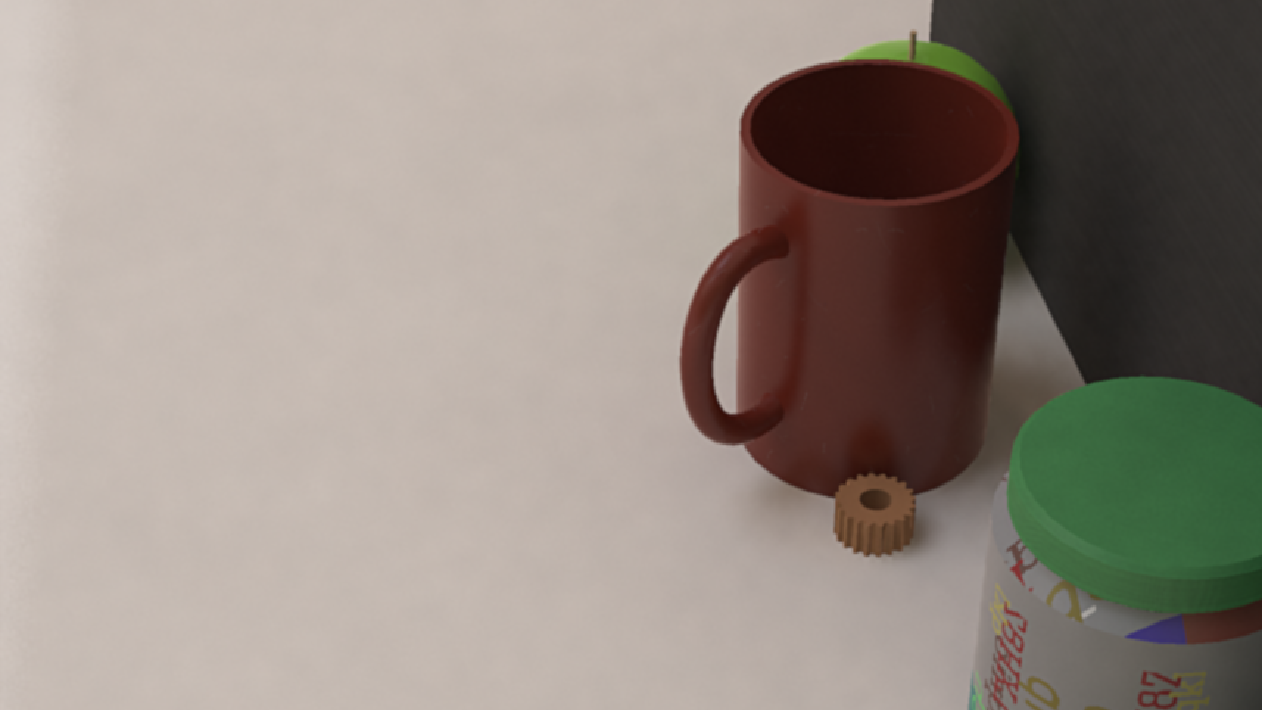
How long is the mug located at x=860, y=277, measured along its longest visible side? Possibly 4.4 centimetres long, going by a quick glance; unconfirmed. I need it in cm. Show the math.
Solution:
Distance from the camera ~ 67.3 cm
Opposite edges: (821, 495), (870, 60)
Span in the image = sqrt((870 - 821)**2 + (495 - 60)**2) = 438 px
Focal length ~ 2170 px
True span = distance from the camera * span in the image / focal length = 67.3 * 438 / 2170 = 13.6 cm
